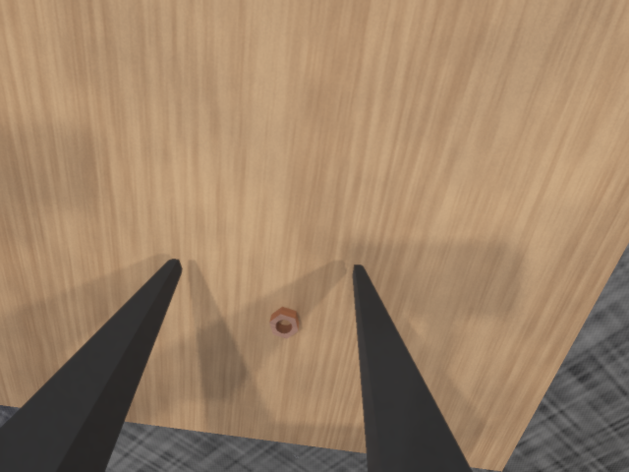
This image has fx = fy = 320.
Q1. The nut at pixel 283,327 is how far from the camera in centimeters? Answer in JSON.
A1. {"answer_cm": 16.2}

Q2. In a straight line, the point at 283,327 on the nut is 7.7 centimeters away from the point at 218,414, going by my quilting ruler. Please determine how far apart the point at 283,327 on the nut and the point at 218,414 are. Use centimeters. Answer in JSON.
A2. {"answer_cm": 7.7}

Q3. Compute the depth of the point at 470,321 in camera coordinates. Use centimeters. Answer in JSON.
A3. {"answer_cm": 16}

